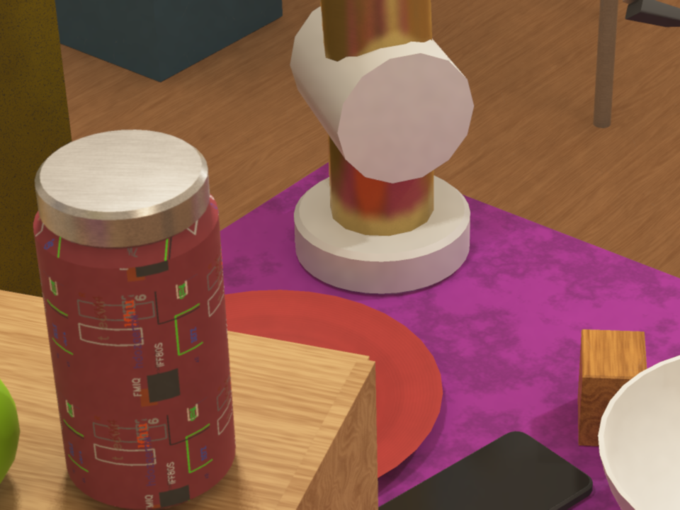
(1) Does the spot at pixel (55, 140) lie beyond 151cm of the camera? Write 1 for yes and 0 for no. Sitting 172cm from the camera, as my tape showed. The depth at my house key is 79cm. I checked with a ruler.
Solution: 1
